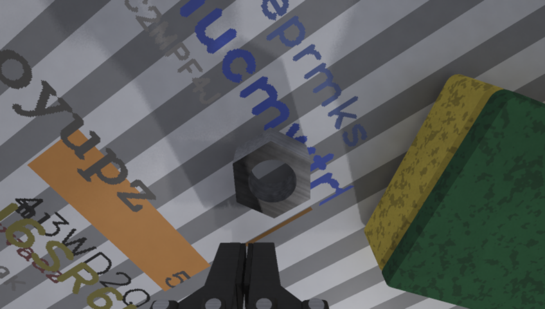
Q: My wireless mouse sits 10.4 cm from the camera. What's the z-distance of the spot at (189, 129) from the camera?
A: 11.6 cm.
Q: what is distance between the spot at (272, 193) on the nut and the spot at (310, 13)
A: 6.2 cm.
